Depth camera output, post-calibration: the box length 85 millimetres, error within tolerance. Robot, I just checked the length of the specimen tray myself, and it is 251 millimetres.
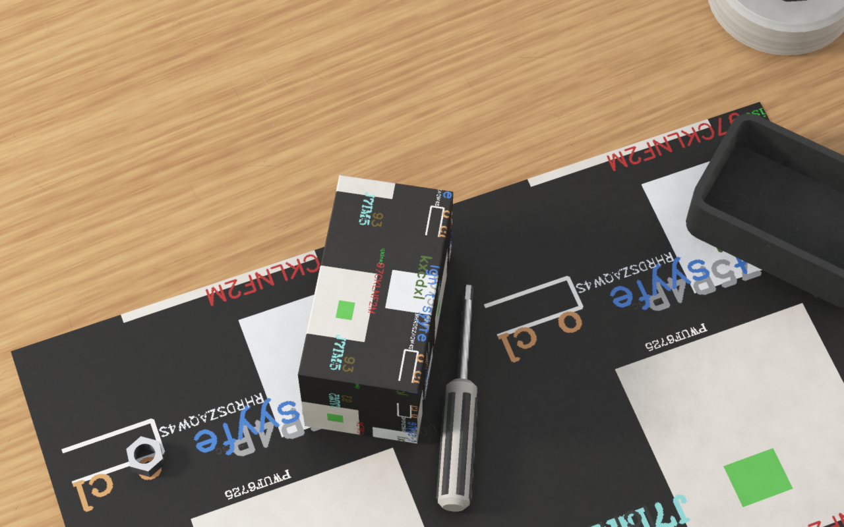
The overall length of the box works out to 85 millimetres.
